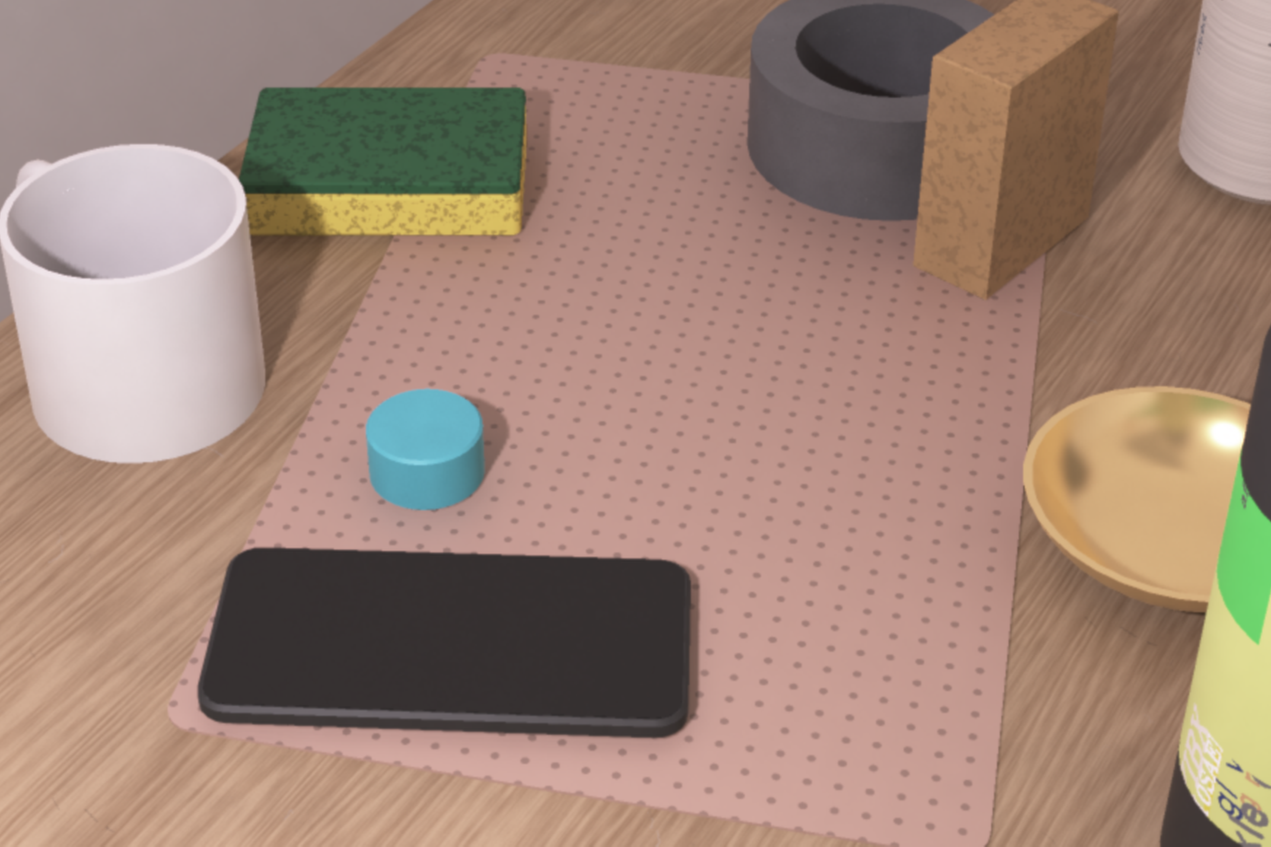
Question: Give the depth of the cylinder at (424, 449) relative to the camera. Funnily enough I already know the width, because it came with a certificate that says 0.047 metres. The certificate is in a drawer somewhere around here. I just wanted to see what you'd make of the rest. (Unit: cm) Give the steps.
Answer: Real span ≈ 4.7 cm (as stated)
Edge pixels: (368, 452), (483, 447)
Span in pixels = √((483 − 368)² + (452 − 447)²) = 115 px
Focal length ≈ 2320 px
Depth = focal length × real span ÷ span in pixels = 2320 × 4.7 ÷ 115 = 94.8 cm
